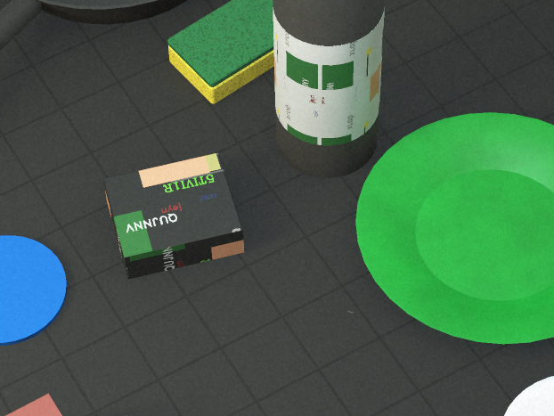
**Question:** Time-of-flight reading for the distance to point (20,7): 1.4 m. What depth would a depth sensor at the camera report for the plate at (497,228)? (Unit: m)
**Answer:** About 1.33 m.

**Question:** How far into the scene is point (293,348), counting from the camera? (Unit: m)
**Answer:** About 1.27 m.

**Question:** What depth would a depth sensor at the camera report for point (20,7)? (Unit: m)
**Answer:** 1.4 m.

